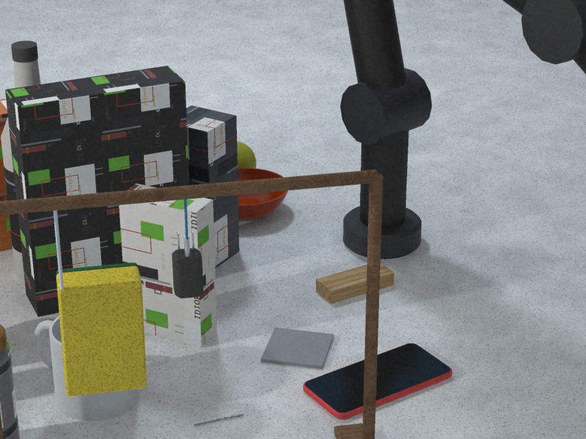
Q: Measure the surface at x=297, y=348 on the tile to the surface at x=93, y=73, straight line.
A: 1 metre.
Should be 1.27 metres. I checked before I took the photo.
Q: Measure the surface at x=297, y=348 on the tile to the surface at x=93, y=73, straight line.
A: 1.27 metres.
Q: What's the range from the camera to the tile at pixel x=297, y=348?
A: 1.93 metres.
